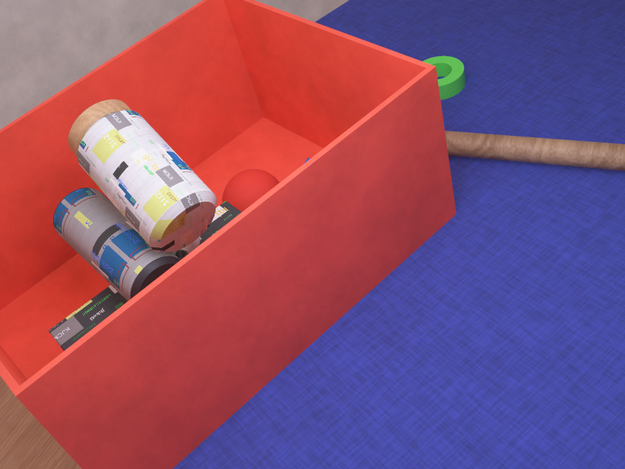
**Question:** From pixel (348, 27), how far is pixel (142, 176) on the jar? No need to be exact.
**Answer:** About 53 cm.

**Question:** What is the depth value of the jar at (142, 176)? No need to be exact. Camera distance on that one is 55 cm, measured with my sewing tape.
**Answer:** 55 cm.

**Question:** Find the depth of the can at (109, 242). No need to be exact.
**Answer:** About 59 cm.

